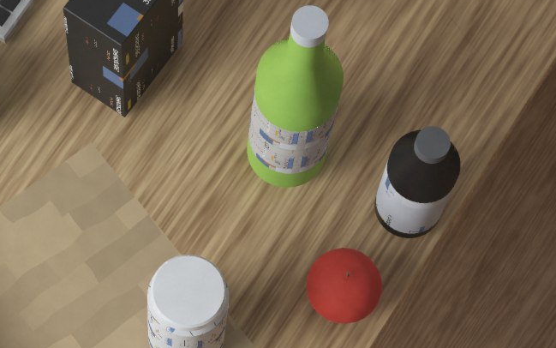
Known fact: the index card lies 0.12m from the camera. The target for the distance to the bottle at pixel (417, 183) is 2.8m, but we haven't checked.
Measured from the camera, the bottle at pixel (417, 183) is 1.64m away.
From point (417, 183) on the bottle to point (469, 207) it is 0.91m.
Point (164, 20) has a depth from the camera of 1.7m.
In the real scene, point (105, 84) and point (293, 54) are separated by 0.27m, point to point.
